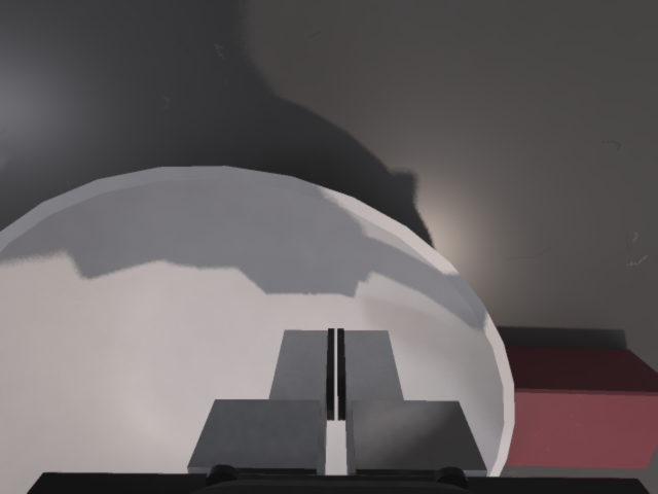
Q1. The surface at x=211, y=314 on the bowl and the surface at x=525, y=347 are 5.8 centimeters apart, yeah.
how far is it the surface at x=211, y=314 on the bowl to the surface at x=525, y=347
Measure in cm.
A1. 5.8 cm

